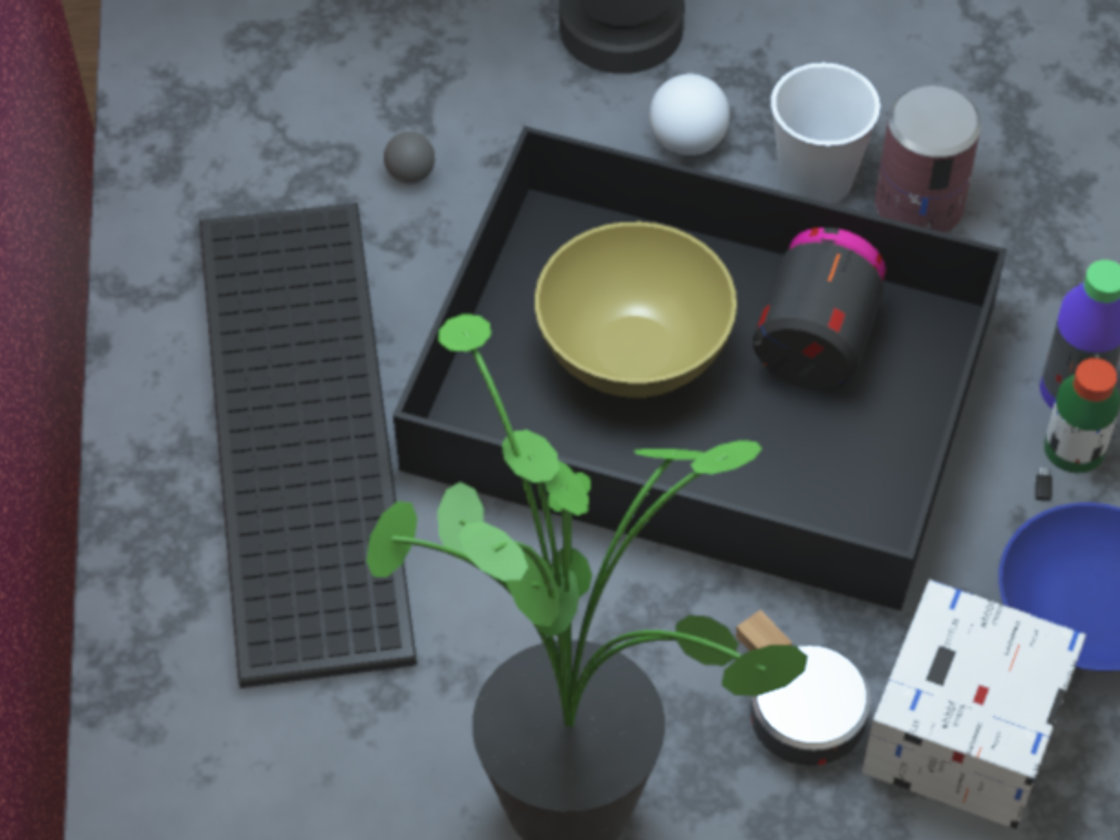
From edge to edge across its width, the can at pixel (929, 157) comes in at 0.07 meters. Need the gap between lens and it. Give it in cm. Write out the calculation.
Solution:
Actual span ≈ 7.0 cm (given)
Edges: (883, 148), (973, 165)
Span in pixels = √((973 − 883)² + (165 − 148)²) = 92 px
Focal length ≈ 2450 px
Distance = focal length × actual span ÷ span in pixels = 2450 × 7.0 ÷ 92 = 186.4 cm
